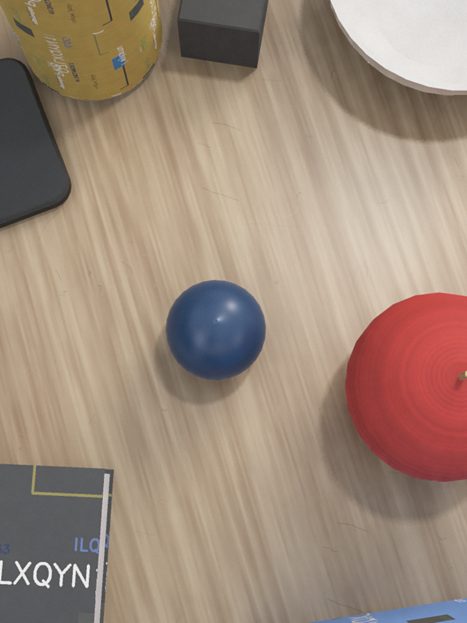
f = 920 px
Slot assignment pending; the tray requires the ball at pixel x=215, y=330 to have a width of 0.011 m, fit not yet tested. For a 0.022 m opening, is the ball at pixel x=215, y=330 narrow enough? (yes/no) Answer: No
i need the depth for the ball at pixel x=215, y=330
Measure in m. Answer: 0.369 m
